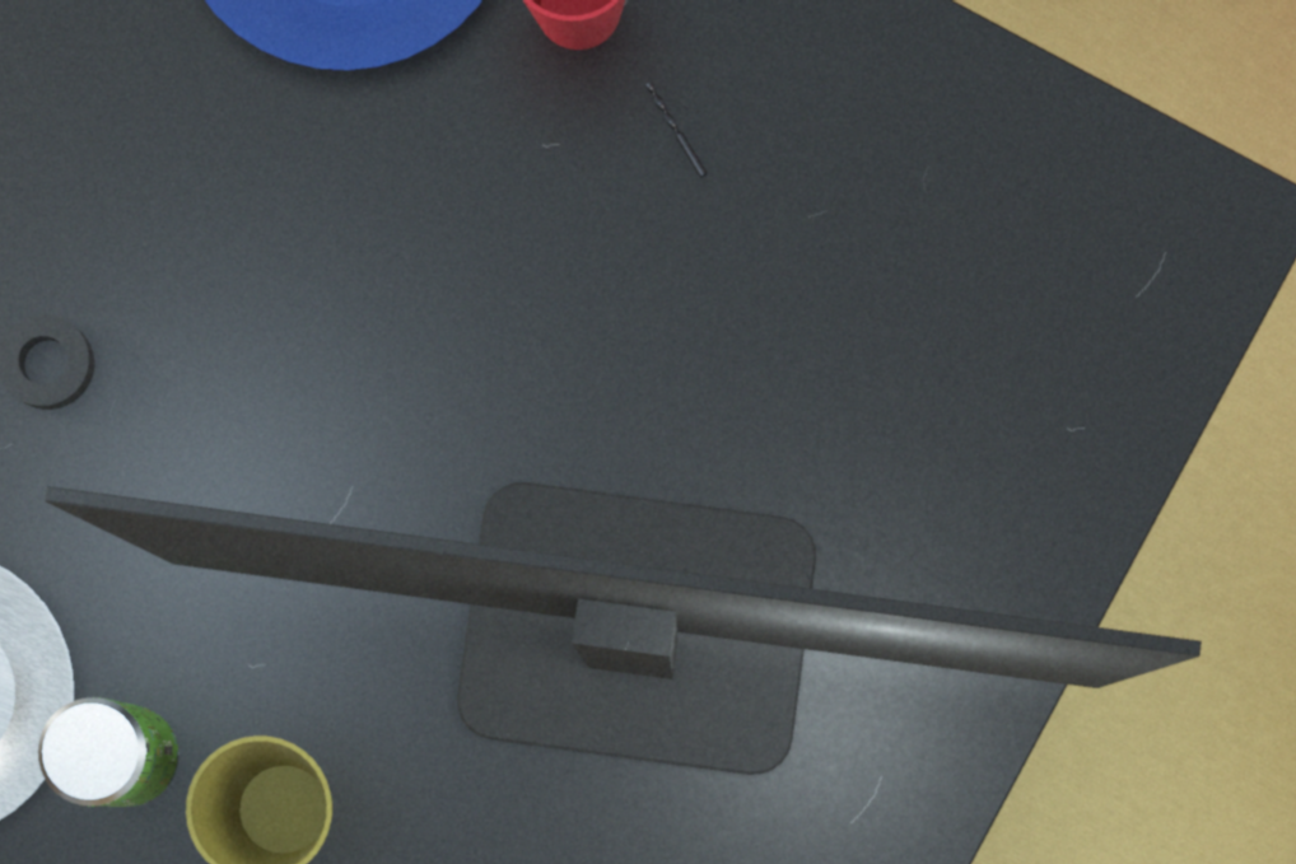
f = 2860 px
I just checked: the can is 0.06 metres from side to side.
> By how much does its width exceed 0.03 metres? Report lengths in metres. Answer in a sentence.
It works out to 0.03 metres.
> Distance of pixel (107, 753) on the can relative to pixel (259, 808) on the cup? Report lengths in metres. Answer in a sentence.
From pixel (259, 808) on the cup to pixel (107, 753) on the can it is 0.13 metres.
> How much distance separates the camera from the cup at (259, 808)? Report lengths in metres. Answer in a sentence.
The cup at (259, 808) is at a depth of 1.74 metres.
